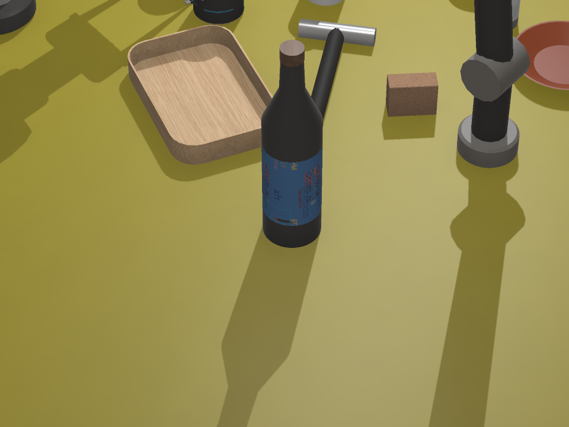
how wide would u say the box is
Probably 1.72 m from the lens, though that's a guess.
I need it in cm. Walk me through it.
Depth ≈ 258.7 cm
Edges: (386, 95), (437, 93)
Span in pixels = sqrt((437 - 386)^2 + (95 - 93)^2) = 51 px
Focal length ≈ 1890 px
Physical span = depth * span in pixels / focal length = 258.7 * 51 / 1890 = 7.0 cm
